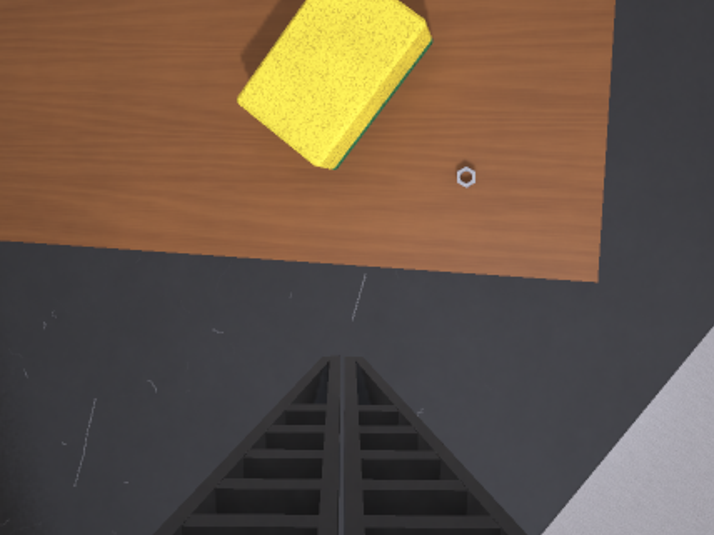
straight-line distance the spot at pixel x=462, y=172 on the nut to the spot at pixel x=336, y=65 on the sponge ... 3.4 inches
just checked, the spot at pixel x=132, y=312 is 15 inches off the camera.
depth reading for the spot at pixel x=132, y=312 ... 15 inches
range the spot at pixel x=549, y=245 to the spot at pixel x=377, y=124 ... 4.3 inches
